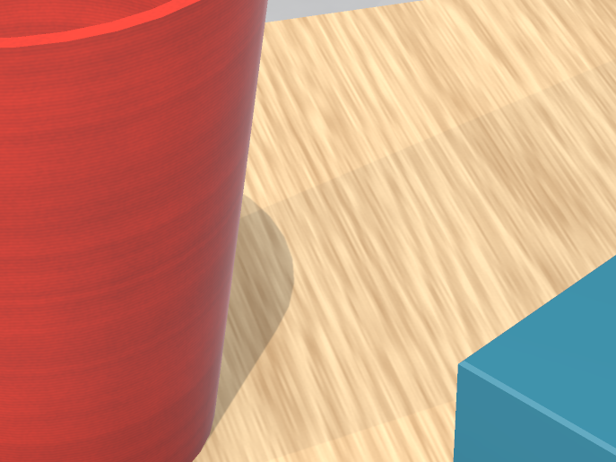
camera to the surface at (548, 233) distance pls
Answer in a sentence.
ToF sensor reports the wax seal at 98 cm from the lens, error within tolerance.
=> It's about 47 cm away.
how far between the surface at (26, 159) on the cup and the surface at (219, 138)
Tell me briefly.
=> Straight line: 4 cm.
